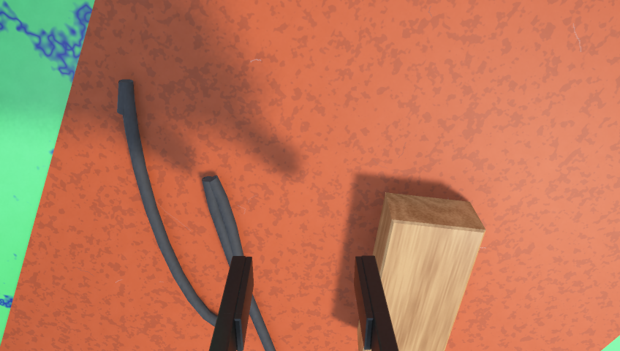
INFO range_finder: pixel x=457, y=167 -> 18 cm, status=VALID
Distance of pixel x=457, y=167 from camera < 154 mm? No
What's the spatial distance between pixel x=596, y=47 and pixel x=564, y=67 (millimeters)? Around 12 mm
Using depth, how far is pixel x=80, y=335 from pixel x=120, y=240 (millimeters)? Around 72 mm
